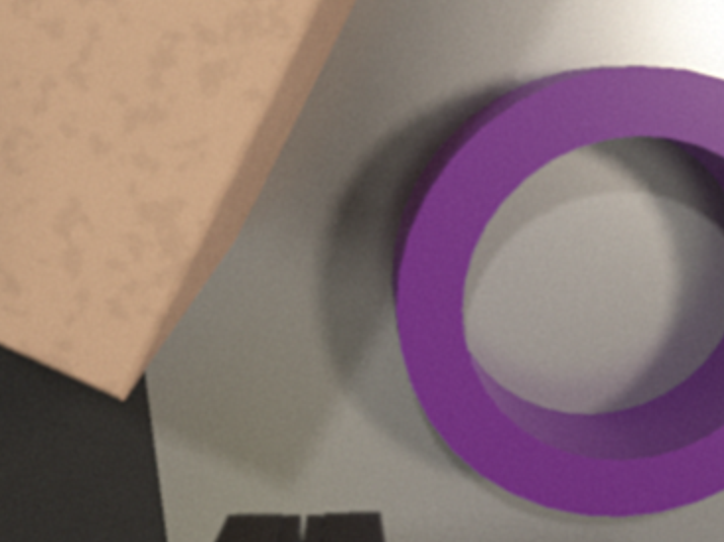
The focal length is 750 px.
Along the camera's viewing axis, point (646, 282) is 19.1 centimeters out.
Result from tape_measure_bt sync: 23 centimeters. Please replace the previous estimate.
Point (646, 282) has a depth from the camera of 23 centimeters.
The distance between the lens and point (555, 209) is 22.4 centimeters.
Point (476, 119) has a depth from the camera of 20.5 centimeters.
